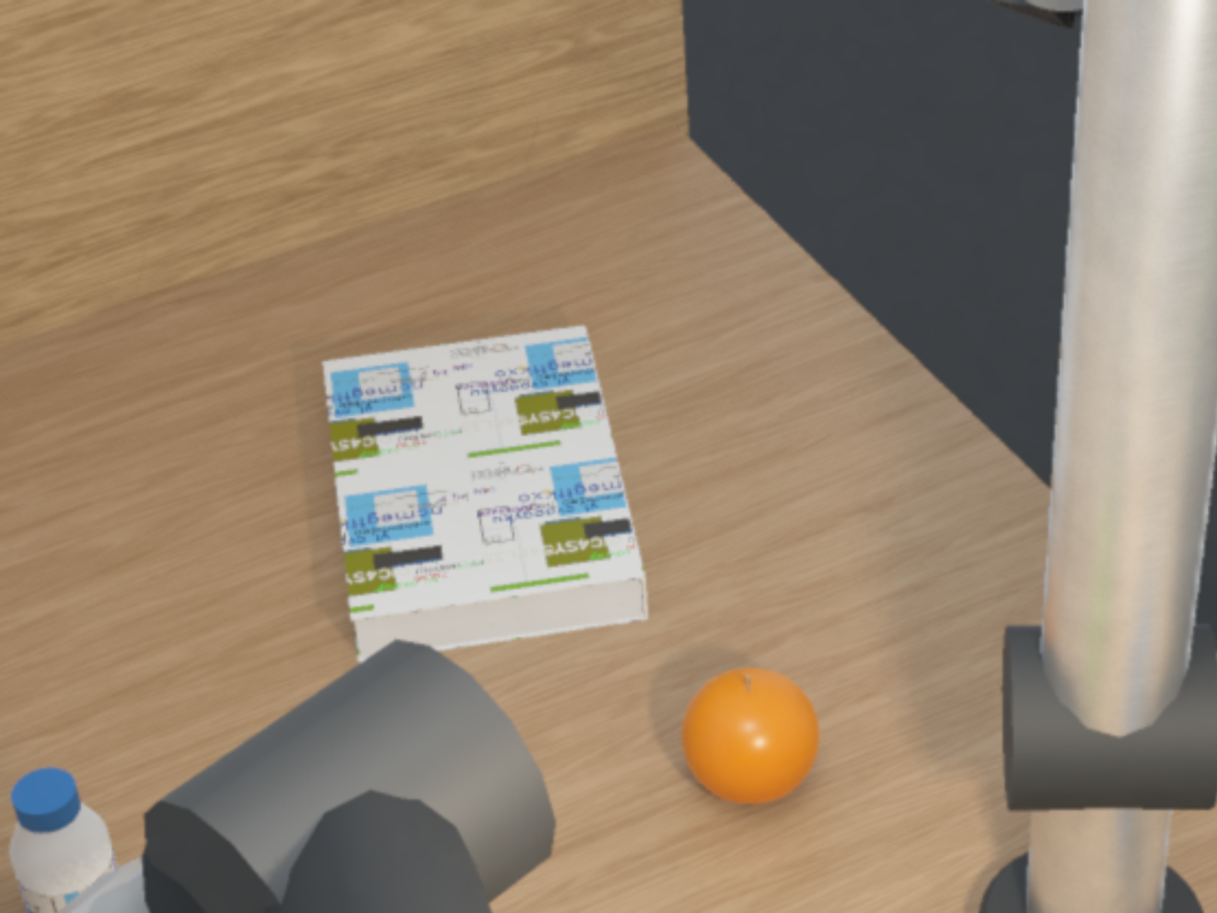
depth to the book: 1.54 m
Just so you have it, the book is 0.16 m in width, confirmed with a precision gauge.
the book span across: 0.16 m
